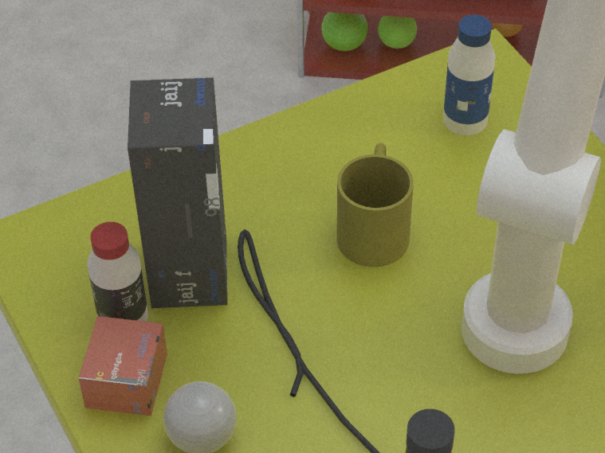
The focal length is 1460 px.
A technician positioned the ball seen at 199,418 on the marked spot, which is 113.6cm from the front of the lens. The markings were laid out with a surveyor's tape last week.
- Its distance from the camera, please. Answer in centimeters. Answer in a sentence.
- The depth is 113.6cm.
